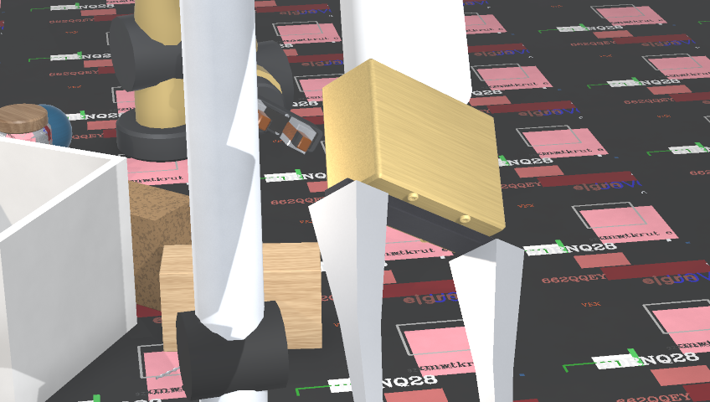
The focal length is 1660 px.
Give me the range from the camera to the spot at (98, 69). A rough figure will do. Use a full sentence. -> The depth of the spot at (98, 69) is 226 cm.
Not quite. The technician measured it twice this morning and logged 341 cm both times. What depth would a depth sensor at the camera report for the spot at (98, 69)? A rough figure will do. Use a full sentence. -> The camera sees the spot at (98, 69) at a depth of 341 cm.
